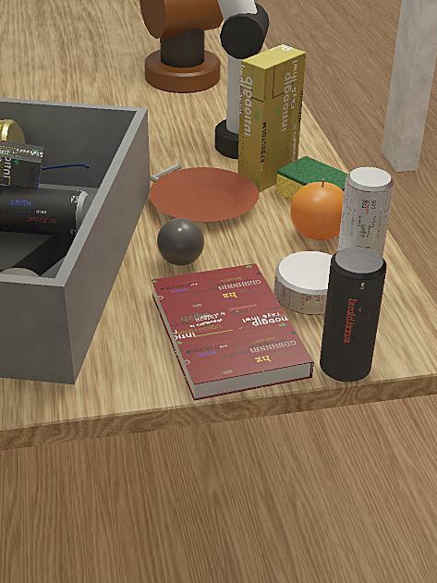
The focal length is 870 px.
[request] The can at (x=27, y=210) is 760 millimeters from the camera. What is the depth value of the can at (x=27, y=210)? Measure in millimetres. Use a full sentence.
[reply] The camera is separated from the can at (x=27, y=210) by 760 millimeters.
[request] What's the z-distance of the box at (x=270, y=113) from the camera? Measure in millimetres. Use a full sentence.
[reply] Seen from the camera, the box at (x=270, y=113) lies at a depth of 879 millimeters.
